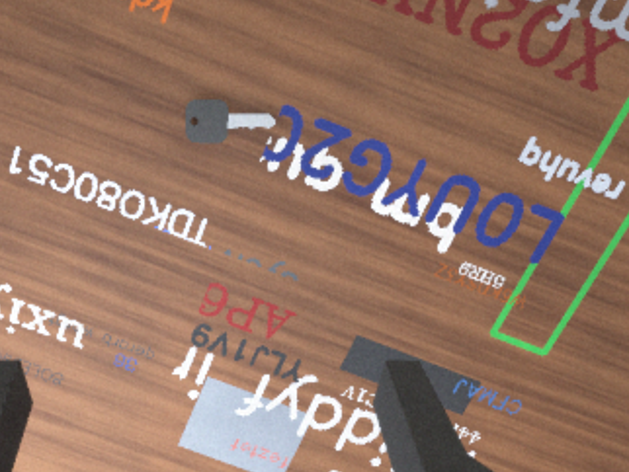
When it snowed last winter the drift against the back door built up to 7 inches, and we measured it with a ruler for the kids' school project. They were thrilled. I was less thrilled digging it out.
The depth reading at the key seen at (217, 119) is 10.2 inches.
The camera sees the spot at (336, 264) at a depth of 11.5 inches.
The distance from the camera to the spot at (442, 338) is 12.2 inches.
